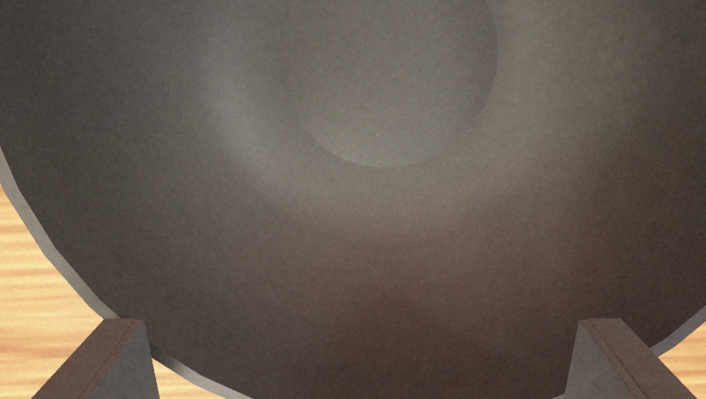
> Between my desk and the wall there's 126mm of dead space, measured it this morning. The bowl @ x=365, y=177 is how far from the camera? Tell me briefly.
Looks like 148mm.
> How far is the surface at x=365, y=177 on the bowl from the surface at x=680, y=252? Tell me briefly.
83mm
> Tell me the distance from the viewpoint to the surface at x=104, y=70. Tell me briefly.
Estimated at 110mm.
